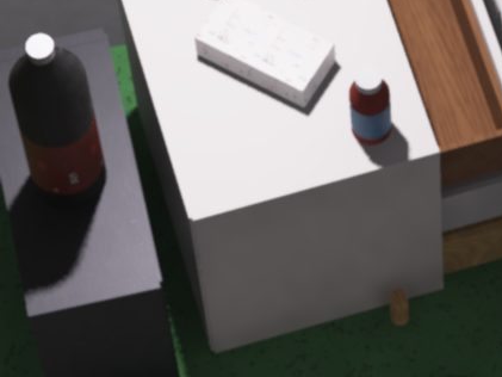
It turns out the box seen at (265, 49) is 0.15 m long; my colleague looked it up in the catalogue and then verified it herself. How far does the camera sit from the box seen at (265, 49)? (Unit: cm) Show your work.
Real size ≈ 15.0 cm (as stated)
Edges: (206, 19), (323, 78)
Apparent size = √((323 - 206)² + (78 - 19)²) = 131 px
Focal length ≈ 3480 px
Distance = focal length × real size / apparent size = 3480 × 15.0 / 131 = 398.5 cm
